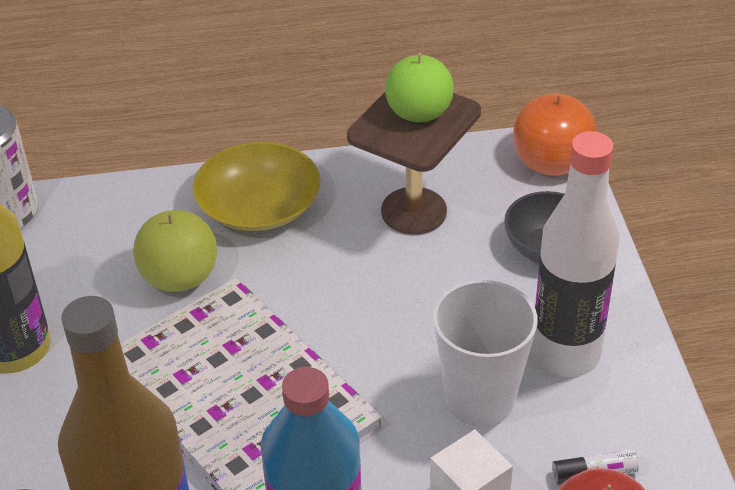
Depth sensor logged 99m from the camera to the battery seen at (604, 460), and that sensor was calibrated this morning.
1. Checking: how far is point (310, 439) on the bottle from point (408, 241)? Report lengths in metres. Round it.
About 0.4m.
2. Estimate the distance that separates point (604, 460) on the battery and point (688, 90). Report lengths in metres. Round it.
About 1.51m.
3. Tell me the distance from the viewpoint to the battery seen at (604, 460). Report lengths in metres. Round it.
About 1.03m, going by the photo. Is 99m a typo?
